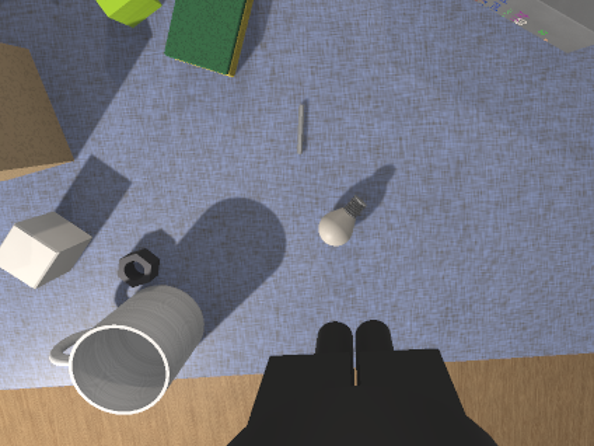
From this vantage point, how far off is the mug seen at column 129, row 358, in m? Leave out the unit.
0.428

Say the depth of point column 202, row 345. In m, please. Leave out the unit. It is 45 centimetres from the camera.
0.45

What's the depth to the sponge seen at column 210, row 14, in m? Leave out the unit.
0.323

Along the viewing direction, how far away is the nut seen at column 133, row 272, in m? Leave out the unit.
0.429

